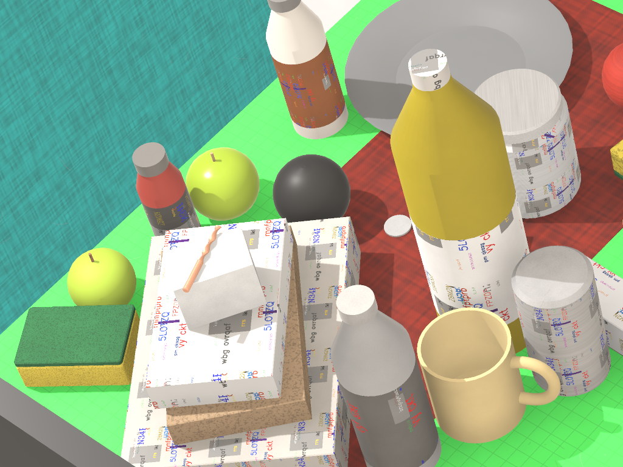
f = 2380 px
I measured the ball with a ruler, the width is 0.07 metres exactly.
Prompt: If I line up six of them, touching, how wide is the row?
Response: That comes to 0.42 metres.

